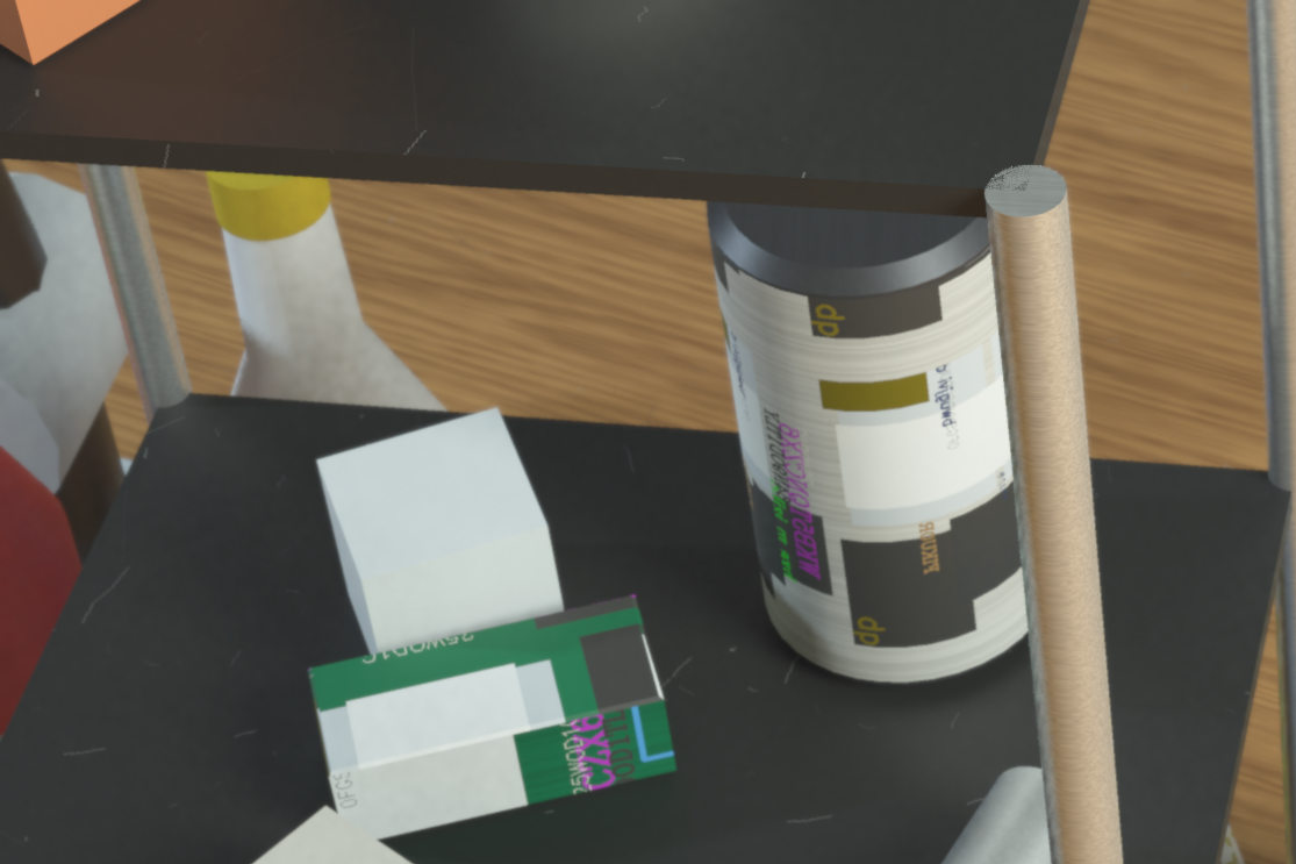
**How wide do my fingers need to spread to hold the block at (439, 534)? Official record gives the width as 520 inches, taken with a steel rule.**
That 520 inches doesn't fit this picture. I'd estimate 1.8 inches.

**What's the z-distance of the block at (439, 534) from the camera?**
39.4 inches

